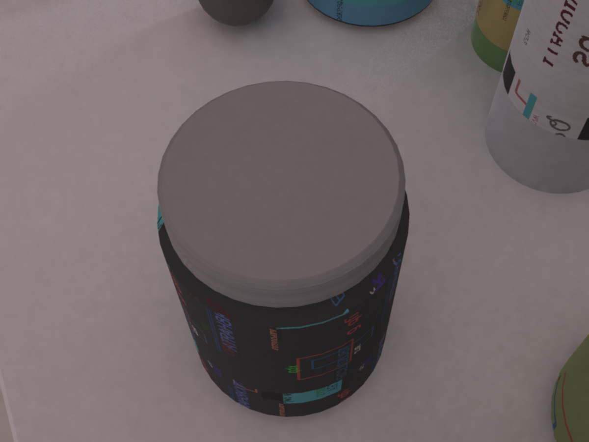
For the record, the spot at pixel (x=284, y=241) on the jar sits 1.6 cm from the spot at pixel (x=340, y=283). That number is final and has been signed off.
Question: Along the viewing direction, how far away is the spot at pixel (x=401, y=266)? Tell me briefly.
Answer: 28.7 cm from the camera.

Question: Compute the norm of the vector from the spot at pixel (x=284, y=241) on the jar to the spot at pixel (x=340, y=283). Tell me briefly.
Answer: Straight line: 1.6 cm.

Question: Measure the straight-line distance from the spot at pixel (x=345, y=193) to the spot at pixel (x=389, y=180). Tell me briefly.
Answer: Straight line: 1.1 cm.

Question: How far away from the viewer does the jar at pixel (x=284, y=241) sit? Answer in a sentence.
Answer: The camera is 18.1 cm from the jar at pixel (x=284, y=241).

